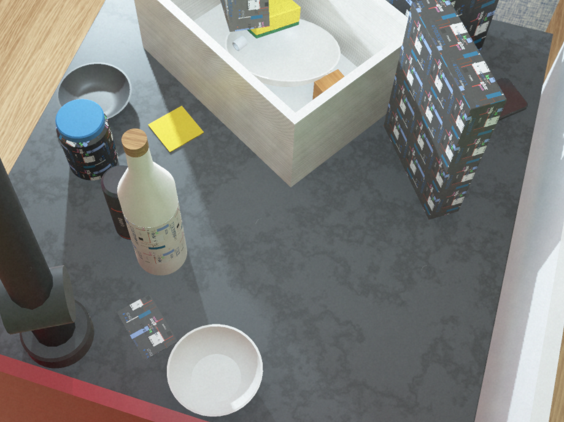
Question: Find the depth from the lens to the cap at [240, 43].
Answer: The depth is 1.347 m.

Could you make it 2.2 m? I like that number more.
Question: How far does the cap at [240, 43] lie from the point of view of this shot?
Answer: Roughly 1.347 m.

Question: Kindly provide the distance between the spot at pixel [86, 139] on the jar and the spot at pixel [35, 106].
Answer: Roughly 1.051 m in a straight line.

